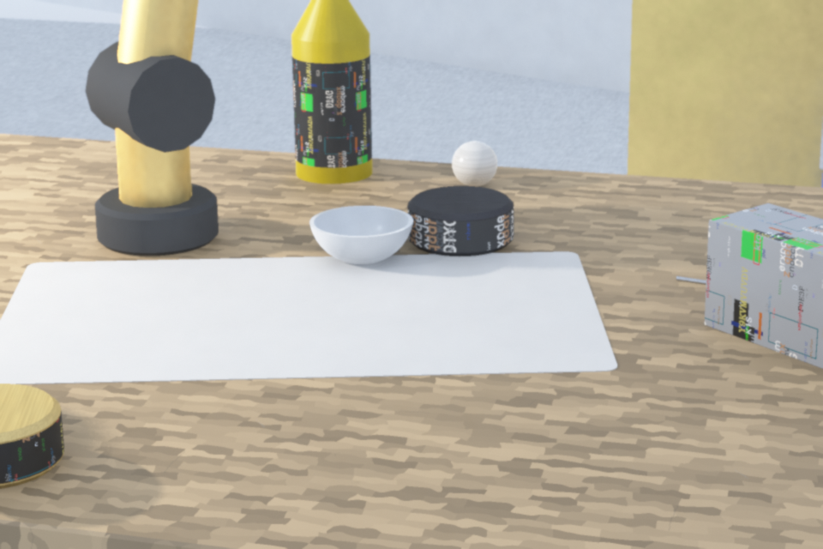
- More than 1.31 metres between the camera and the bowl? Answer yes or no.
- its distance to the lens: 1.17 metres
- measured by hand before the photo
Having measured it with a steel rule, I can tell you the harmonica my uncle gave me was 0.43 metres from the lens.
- No.
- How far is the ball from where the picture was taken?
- Roughly 1.27 metres.
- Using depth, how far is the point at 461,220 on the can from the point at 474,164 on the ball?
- Roughly 0.14 metres.
